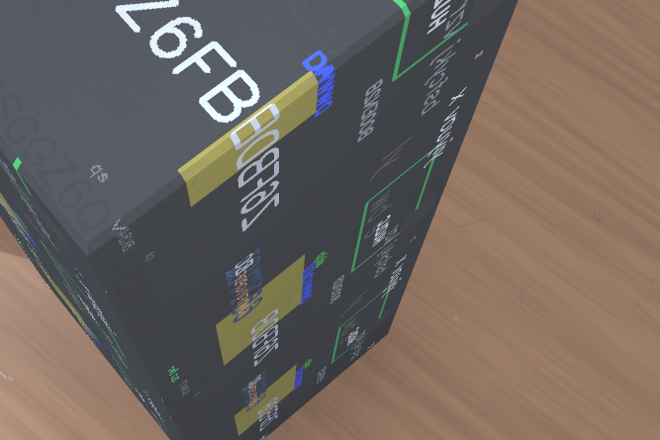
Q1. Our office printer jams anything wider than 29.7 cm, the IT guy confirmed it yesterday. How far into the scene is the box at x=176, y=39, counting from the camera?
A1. About 11 cm

